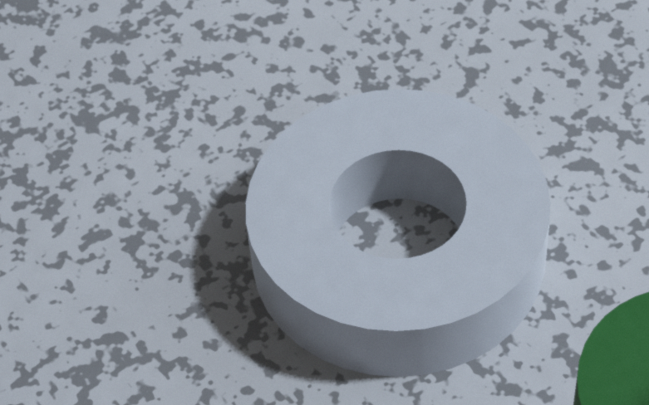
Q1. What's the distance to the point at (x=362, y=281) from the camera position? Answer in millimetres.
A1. 364 millimetres

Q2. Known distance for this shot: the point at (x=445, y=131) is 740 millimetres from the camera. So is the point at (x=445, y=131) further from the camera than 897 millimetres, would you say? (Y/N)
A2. N

